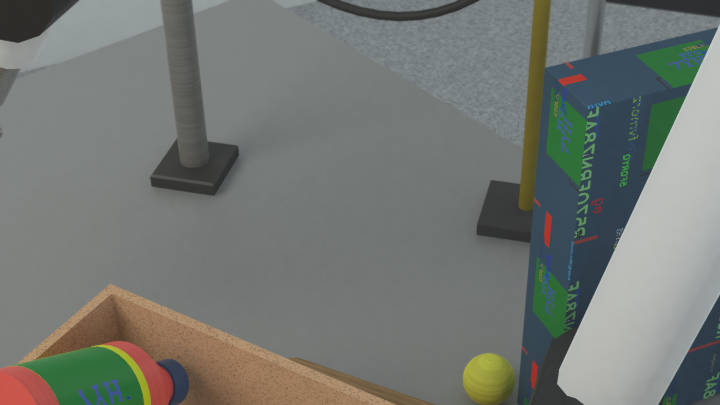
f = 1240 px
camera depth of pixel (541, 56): 1.03 m
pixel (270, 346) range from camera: 1.008 m
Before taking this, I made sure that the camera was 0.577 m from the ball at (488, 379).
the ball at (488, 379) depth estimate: 0.577 m
